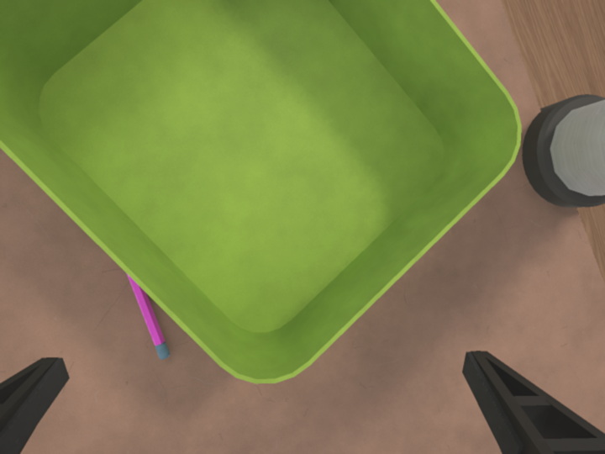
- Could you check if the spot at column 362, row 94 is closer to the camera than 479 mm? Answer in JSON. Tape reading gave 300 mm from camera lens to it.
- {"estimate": true}
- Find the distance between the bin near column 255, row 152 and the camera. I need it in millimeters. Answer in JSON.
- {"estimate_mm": 290}
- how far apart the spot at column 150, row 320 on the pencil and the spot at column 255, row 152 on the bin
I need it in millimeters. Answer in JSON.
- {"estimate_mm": 141}
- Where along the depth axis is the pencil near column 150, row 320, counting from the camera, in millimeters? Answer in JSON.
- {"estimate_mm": 279}
